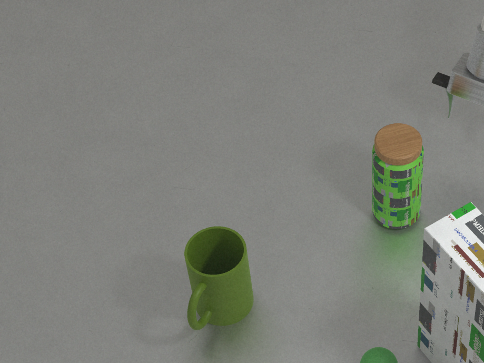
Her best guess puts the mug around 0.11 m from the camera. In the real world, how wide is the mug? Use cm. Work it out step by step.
Depth ≈ 132.3 cm
Endpoints: (190, 280), (250, 272)
Apparent size = sqrt((250 - 190)^2 + (280 - 272)^2) = 61 px
Focal length ≈ 1180 px
Real size = depth * apparent size / focal length = 132.3 * 61 / 1180 = 6.8 cm
